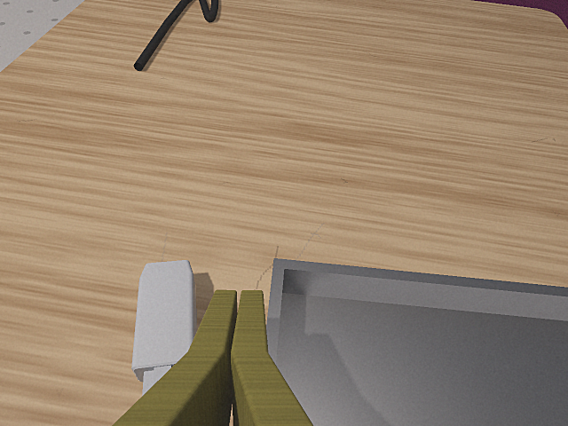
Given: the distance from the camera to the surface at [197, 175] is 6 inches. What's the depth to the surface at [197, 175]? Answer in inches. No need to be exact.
6 inches from the camera.
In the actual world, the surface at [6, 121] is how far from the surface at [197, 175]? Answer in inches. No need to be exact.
It comes to 3 inches.
